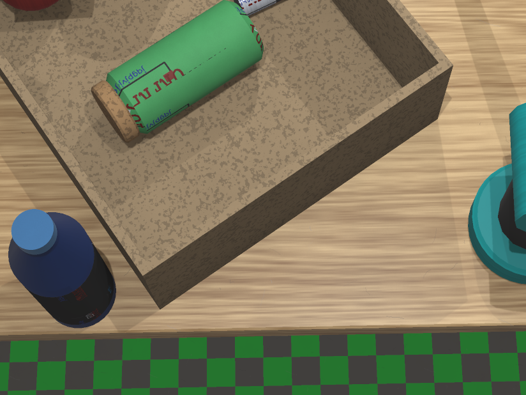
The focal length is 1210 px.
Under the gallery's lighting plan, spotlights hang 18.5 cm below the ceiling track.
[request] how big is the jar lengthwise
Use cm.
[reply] 15.1
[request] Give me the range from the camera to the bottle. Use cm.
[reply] 88.5
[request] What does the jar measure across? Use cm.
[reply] 6.2
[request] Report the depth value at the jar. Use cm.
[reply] 103.7
